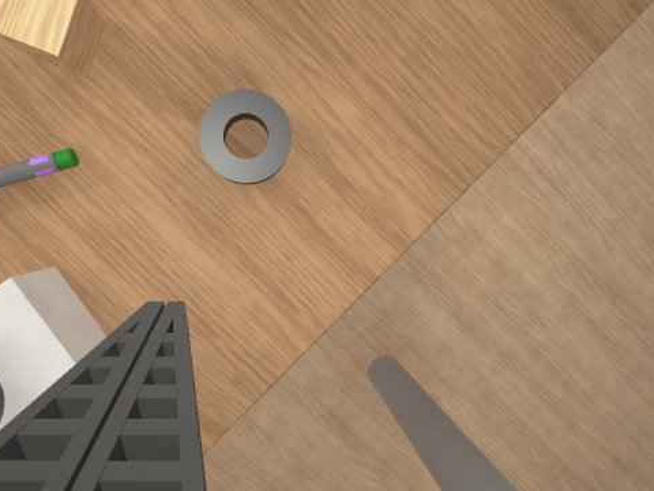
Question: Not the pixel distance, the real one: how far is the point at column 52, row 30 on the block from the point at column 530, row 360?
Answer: 126.5 centimeters

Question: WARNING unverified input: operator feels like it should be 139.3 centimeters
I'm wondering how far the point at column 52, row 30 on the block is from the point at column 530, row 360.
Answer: 126.5 centimeters

